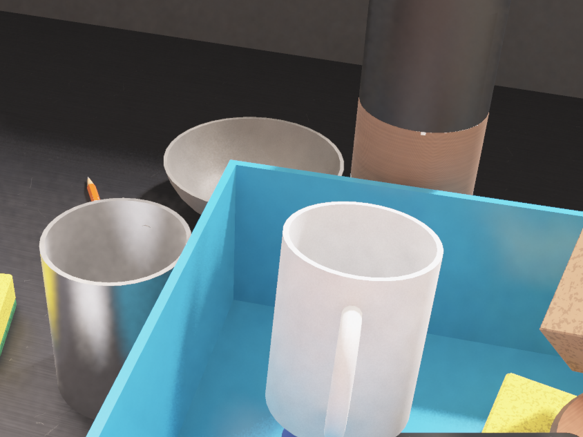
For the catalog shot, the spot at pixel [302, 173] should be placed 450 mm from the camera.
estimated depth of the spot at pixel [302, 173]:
591 mm.
